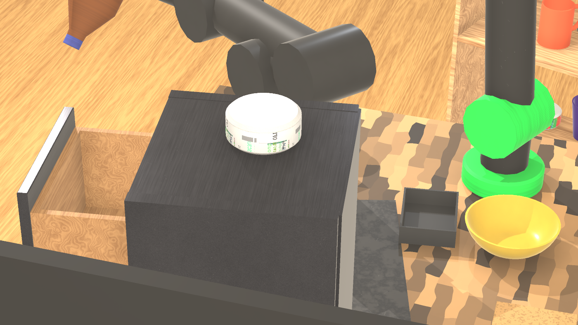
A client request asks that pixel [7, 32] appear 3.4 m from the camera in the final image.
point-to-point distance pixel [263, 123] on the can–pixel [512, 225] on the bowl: 0.6 m.
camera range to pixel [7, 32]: 4.1 m.
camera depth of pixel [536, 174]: 2 m.
